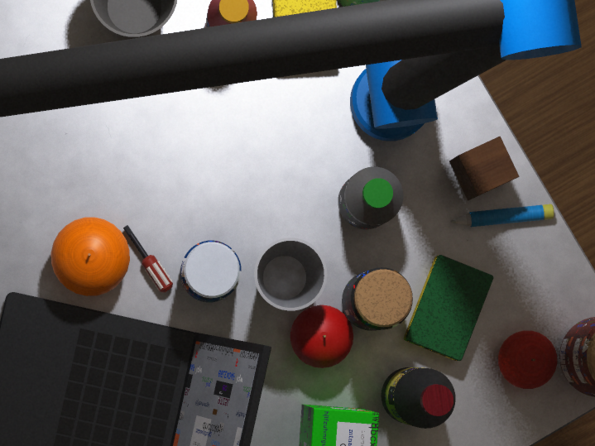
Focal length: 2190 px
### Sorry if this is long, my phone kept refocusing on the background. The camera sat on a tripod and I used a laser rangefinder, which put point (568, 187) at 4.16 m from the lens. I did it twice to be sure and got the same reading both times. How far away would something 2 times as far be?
8.32 m

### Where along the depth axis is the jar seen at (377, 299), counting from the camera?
2.81 m

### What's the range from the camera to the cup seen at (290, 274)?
2.97 m

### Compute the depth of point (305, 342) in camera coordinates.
2.9 m

